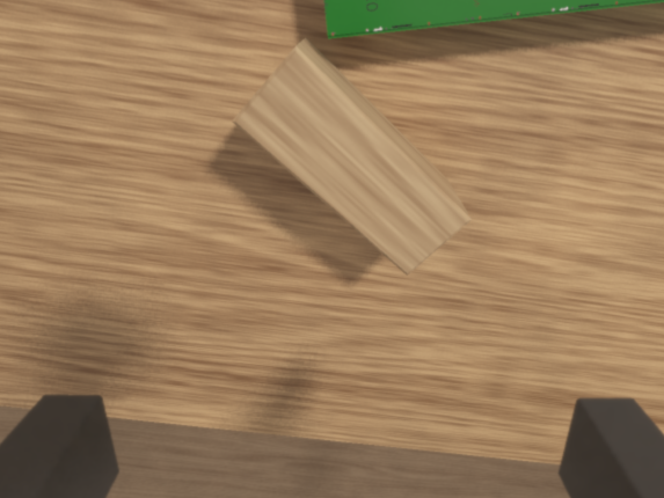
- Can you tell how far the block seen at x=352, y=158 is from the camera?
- approximately 15.7 centimeters
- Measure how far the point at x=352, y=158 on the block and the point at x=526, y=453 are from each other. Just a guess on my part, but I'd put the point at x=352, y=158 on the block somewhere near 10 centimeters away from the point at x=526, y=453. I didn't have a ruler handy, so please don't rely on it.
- approximately 21.3 centimeters
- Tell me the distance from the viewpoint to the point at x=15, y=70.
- approximately 19.1 centimeters
